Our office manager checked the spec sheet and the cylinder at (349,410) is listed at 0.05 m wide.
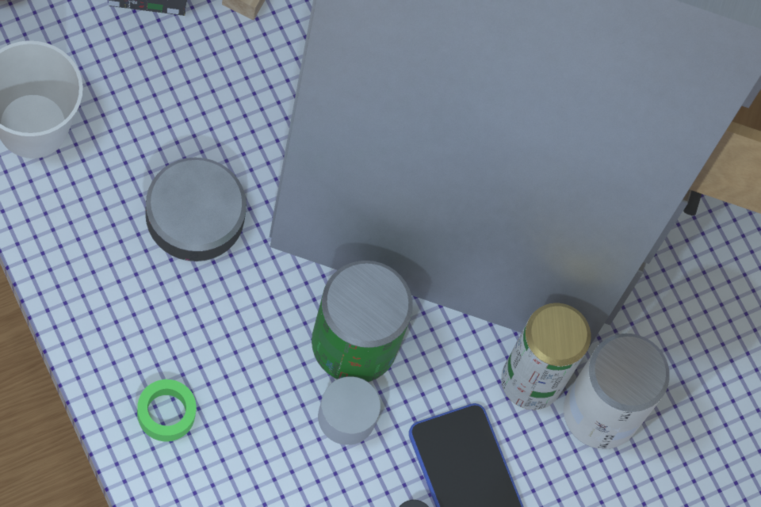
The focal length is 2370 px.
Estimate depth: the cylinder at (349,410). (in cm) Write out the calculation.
Real size = 5.0 cm, as given
Opposite edges: (321, 401), (376, 420)
Size in pixels = √((376 - 321)² + (420 - 401)²) = 58 px
Distance from the camera = focal length · real size / size in pixels = 2370 · 5.0 / 58 = 204.3 cm
